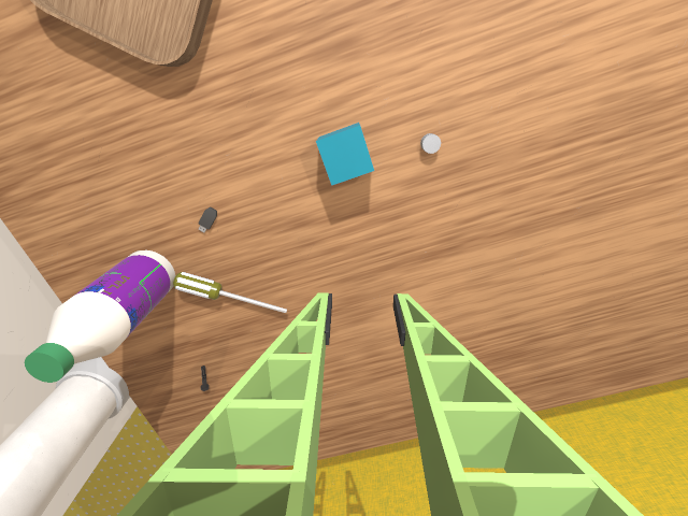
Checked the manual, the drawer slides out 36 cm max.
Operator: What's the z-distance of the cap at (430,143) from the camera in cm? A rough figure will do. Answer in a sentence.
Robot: Its depth is about 38 cm.
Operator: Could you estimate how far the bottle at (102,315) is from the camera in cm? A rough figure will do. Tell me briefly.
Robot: Estimated at 33 cm.
